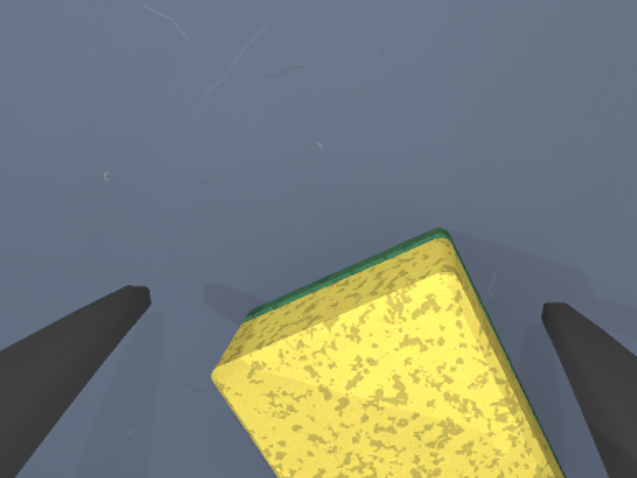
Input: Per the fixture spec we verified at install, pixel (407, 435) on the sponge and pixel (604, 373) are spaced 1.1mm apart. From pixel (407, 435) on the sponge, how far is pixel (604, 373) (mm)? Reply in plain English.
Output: That 1.1mm doesn't fit this picture. I'd estimate 43mm.
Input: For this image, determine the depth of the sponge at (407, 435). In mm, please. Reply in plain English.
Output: Close to 111mm.
